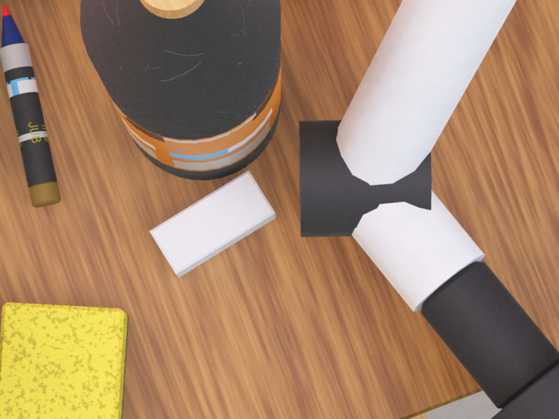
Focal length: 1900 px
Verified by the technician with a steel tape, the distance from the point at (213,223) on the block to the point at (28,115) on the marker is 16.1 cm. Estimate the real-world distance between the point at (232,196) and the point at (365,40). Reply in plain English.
16.2 cm
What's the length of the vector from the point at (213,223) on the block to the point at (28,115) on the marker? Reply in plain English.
It's 16.1 cm.
